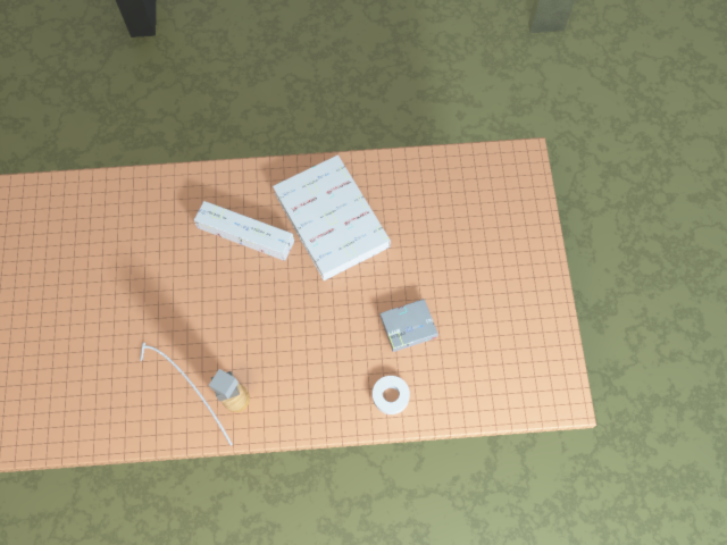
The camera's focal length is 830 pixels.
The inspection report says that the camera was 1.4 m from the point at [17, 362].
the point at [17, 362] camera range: 1.4 m
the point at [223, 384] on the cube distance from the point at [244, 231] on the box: 0.32 m
